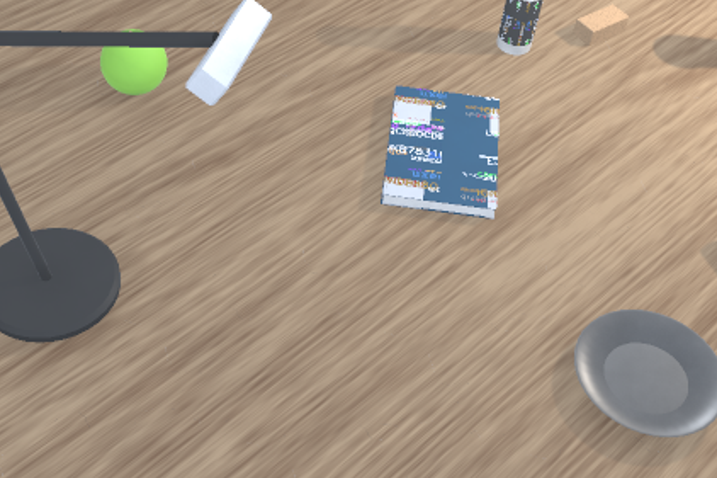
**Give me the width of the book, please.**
Approx. 130 mm.

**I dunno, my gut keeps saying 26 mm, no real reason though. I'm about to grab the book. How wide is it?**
Approx. 130 mm.

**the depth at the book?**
Approx. 1211 mm.

